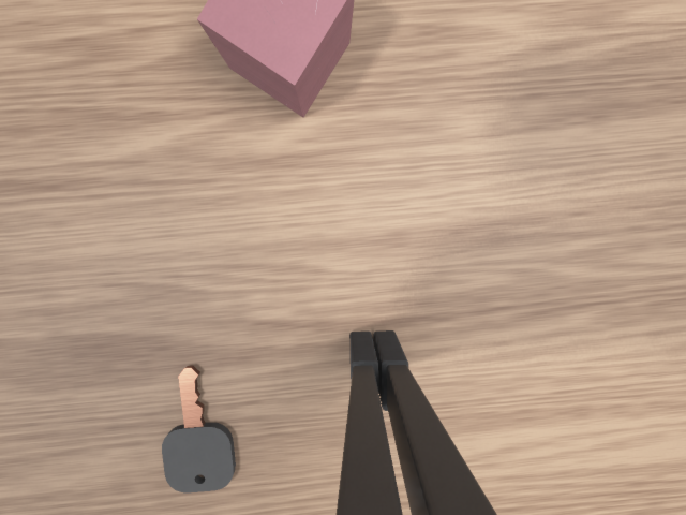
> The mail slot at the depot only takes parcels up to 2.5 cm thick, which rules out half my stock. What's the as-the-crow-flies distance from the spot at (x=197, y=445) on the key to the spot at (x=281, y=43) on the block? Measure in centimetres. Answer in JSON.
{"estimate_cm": 14.2}
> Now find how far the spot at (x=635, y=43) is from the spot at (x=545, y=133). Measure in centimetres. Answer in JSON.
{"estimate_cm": 4.5}
